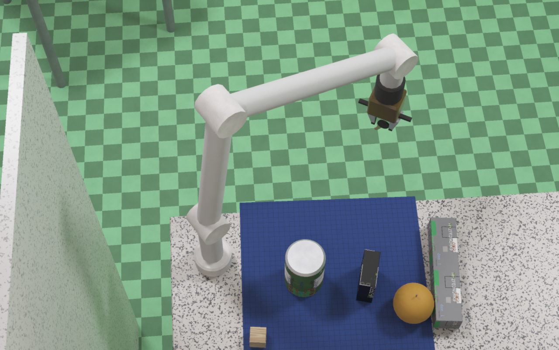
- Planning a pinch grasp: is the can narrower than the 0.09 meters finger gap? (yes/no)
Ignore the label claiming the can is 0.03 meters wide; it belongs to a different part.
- Yes
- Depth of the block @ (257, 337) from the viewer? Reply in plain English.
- 1.67 meters.
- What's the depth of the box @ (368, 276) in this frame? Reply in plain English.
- I'd estimate 1.68 meters.
